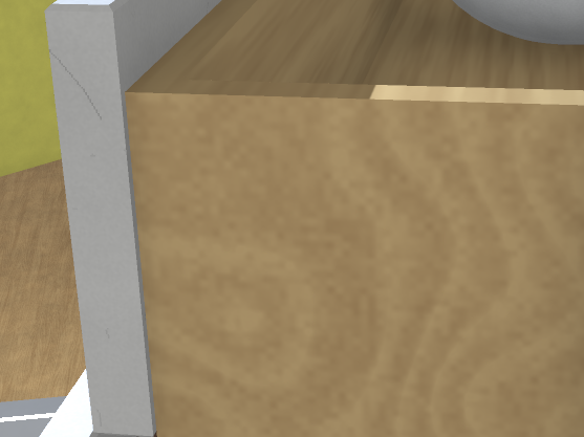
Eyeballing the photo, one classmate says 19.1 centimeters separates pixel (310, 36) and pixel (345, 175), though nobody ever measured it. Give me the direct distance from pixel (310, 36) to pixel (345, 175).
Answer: 13.2 centimeters
